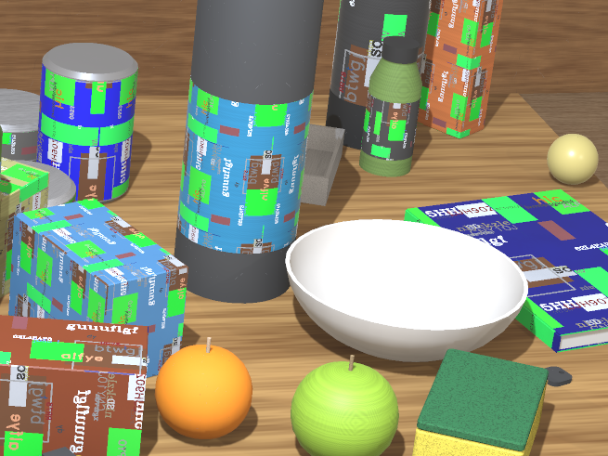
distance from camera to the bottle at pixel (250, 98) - 1.5 meters
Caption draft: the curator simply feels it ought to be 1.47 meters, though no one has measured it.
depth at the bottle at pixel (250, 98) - 1.5 meters
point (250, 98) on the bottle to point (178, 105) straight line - 0.4 meters
